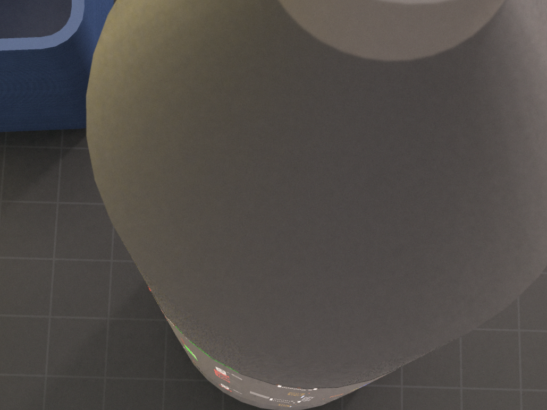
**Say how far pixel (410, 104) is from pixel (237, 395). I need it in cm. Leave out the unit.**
25.5

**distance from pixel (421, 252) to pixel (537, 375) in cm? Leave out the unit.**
27.1

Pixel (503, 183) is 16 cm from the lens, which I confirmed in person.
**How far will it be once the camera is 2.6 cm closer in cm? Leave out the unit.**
13.4

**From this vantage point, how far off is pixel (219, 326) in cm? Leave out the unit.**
18.2

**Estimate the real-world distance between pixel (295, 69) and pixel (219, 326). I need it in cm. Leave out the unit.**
6.1

